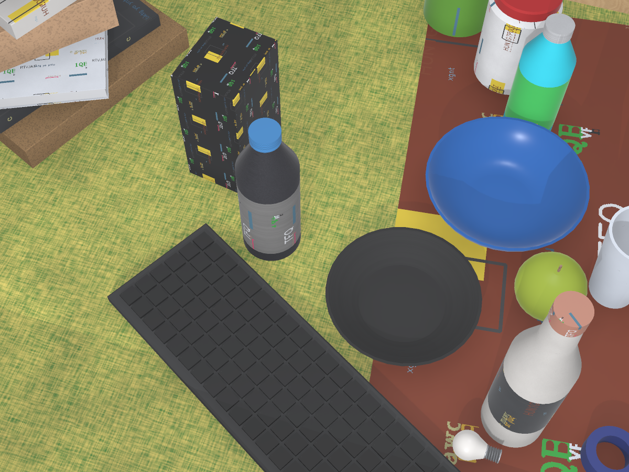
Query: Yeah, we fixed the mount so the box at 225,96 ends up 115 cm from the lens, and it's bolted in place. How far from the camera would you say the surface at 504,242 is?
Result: about 128 cm
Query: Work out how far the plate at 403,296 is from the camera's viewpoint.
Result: about 124.3 cm
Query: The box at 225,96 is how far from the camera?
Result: 115 cm
